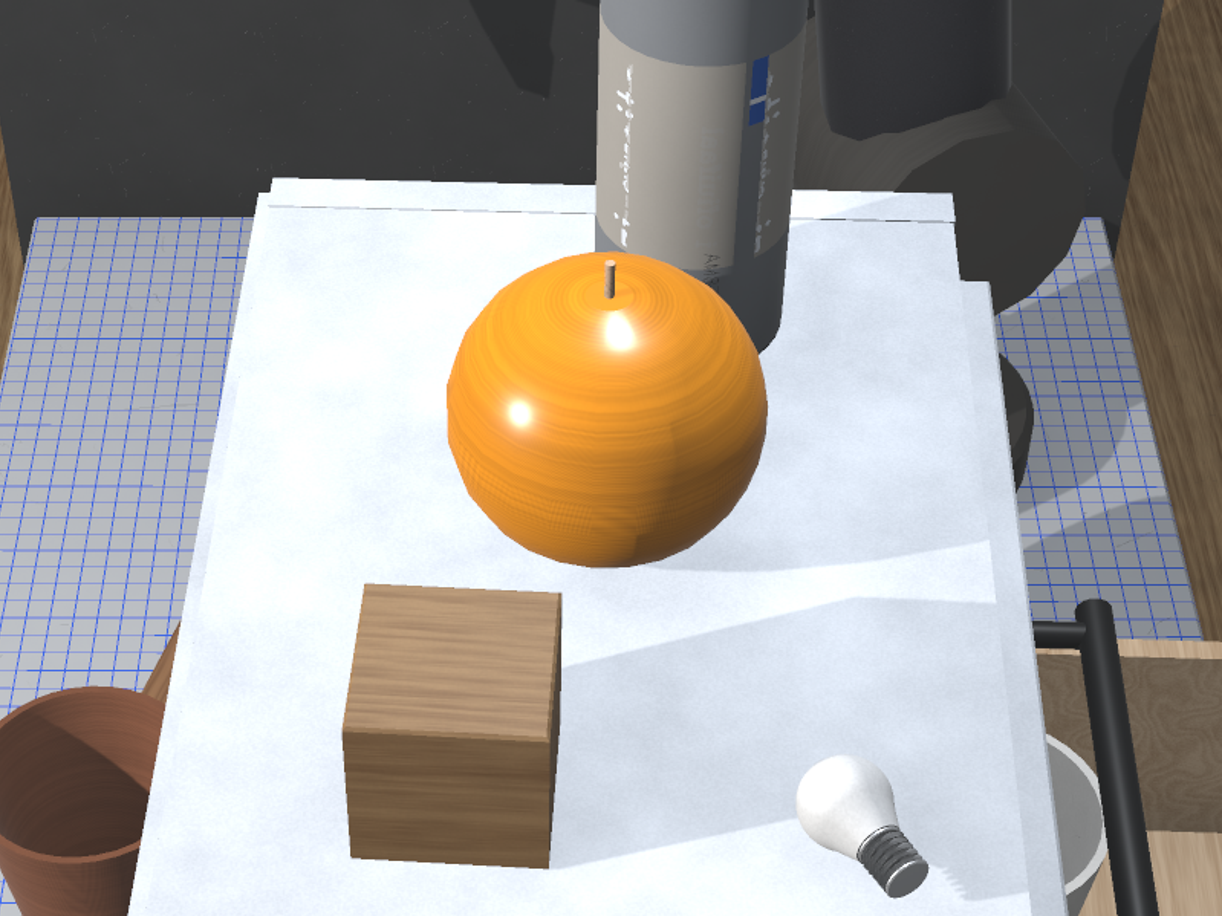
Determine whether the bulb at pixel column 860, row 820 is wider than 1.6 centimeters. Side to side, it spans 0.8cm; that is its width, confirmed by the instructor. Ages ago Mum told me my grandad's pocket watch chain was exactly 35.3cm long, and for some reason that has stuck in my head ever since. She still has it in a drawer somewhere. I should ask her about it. no
